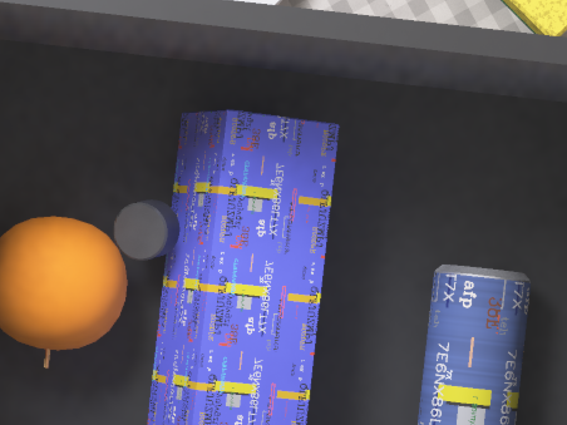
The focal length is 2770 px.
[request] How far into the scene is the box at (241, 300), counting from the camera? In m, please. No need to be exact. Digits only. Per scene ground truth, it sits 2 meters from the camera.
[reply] 2
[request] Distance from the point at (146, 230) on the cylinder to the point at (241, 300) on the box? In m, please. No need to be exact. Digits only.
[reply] 0.1
